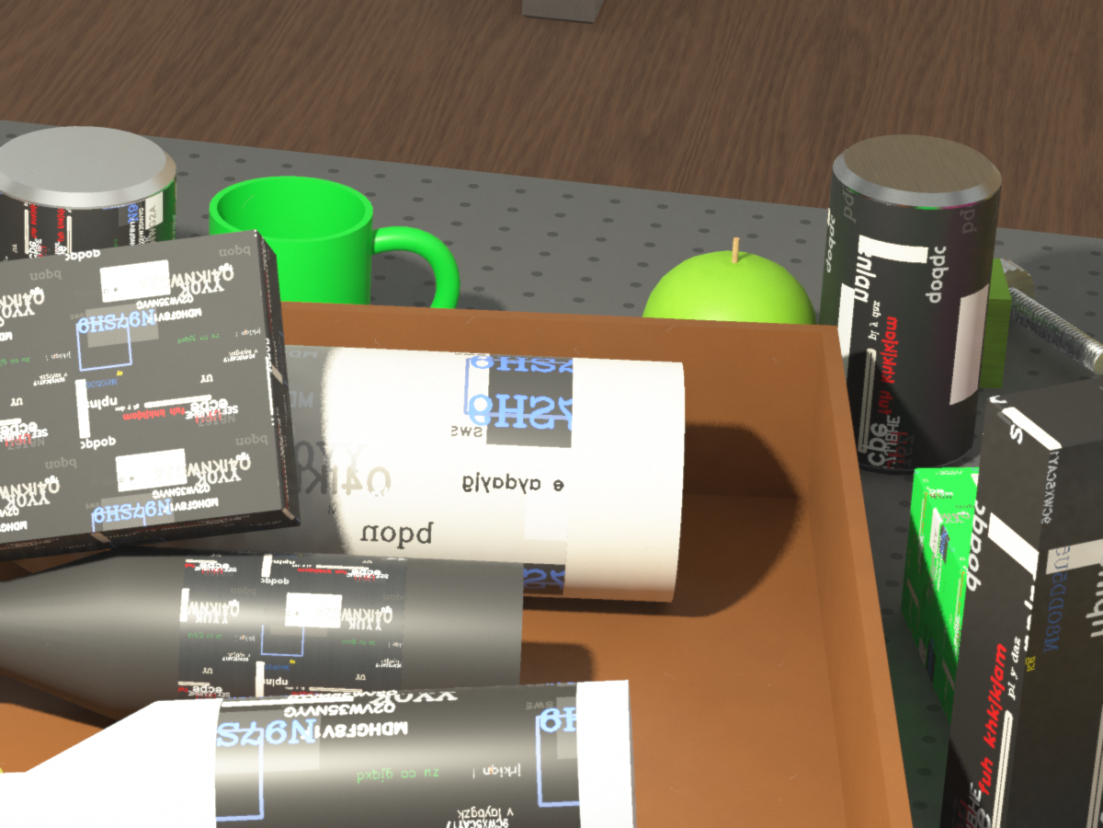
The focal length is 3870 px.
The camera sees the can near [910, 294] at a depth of 1.5 metres.
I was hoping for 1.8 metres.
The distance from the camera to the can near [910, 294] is 1.5 metres.
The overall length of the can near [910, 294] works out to 0.13 metres.
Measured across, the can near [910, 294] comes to 0.07 metres.
